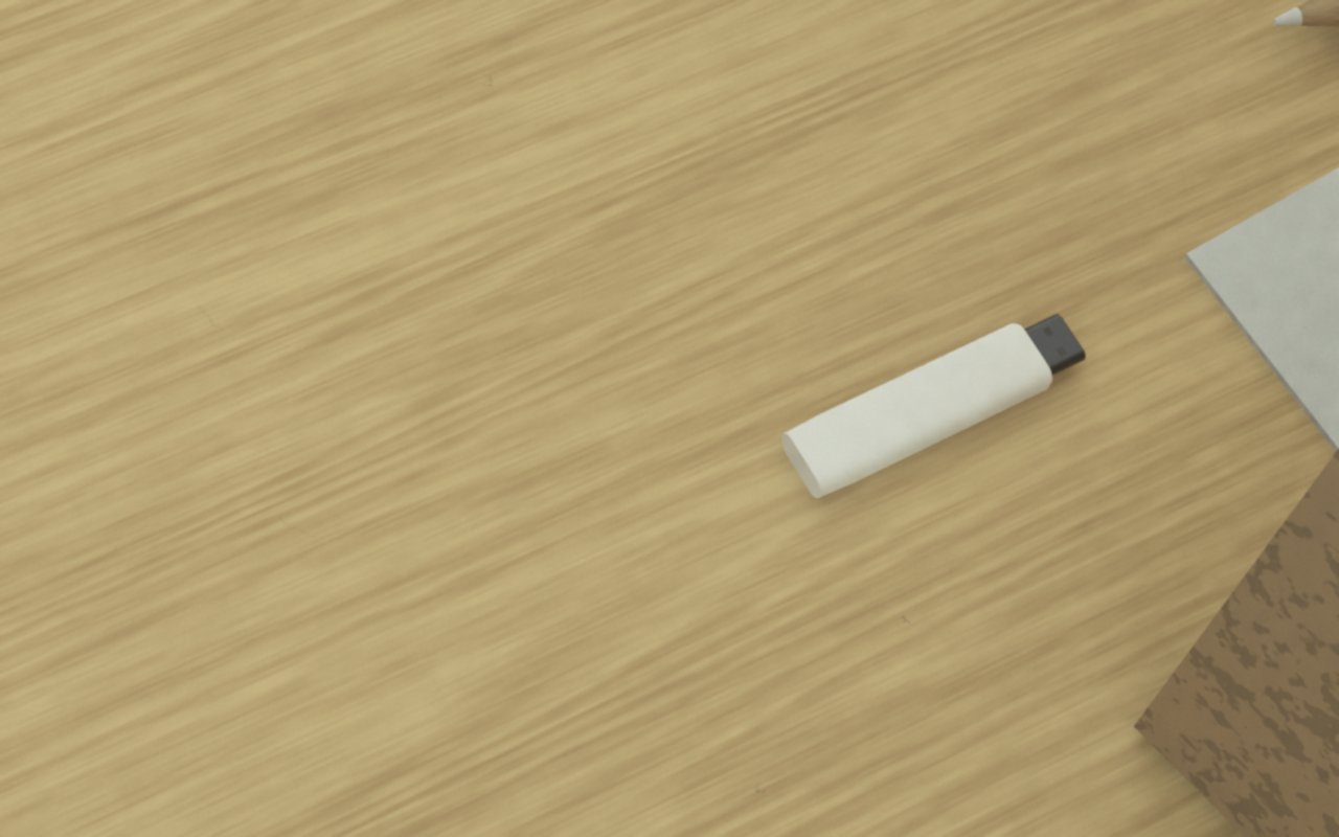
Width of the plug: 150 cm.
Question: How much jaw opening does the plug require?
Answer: About 1.1 cm, going by the photo. Is 150 cm a typo?

